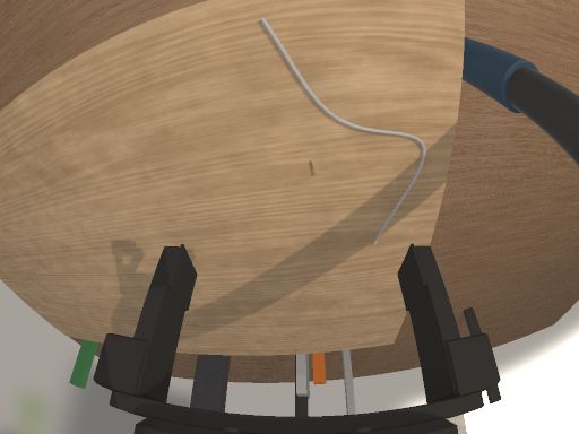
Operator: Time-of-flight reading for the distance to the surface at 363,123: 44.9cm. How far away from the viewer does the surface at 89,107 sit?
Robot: About 40.9cm.
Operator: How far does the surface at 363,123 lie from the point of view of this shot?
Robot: 44.9cm.
